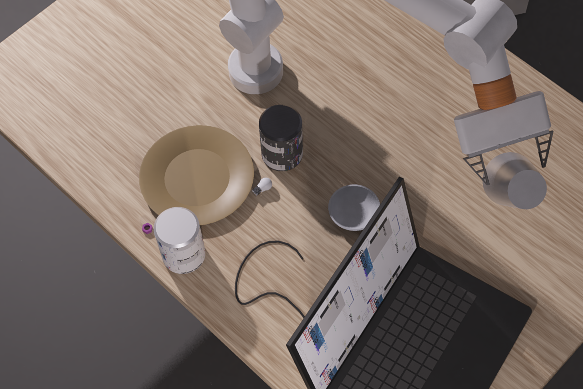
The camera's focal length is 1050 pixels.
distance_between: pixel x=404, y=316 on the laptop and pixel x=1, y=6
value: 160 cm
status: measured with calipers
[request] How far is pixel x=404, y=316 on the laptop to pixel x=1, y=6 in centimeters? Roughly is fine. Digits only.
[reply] 160
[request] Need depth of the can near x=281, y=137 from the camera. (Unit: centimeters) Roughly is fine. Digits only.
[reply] 175
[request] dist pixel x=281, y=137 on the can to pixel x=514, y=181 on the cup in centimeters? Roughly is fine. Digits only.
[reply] 40
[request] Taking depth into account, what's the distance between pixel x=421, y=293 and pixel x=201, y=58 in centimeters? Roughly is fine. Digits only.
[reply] 62
